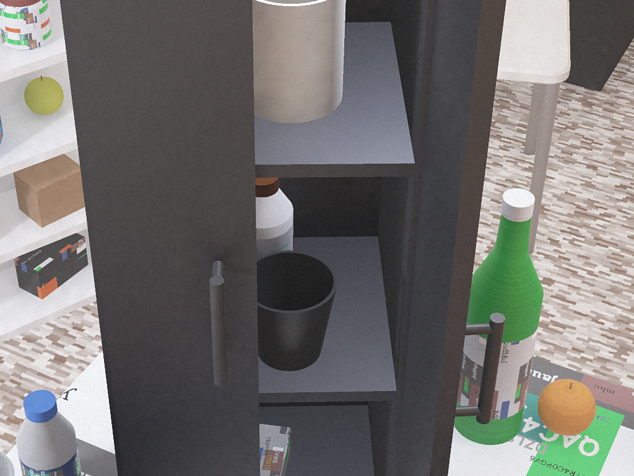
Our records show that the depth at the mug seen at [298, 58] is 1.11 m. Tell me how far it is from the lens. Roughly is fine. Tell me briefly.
The depth is 1.11 m.
